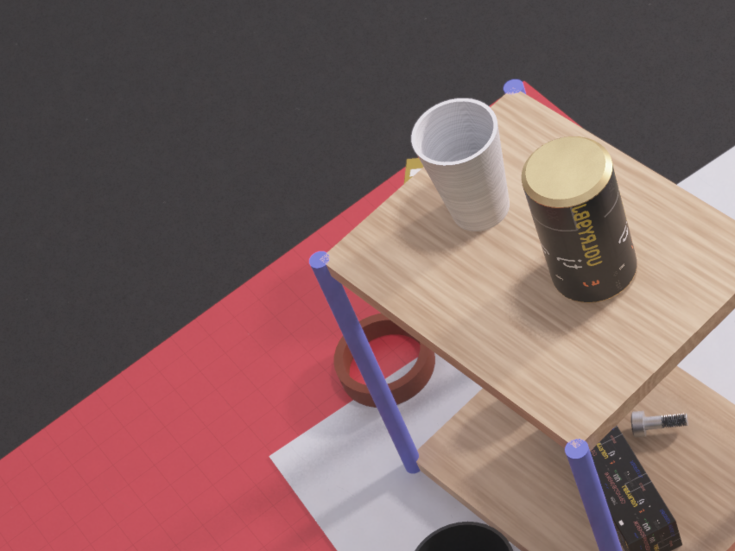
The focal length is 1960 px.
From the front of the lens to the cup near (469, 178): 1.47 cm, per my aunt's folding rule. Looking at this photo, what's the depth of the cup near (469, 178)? I think there's been a mix-up: it looks like 1.47 m, not 1.47 cm.
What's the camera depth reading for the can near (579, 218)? Roughly 1.38 m.
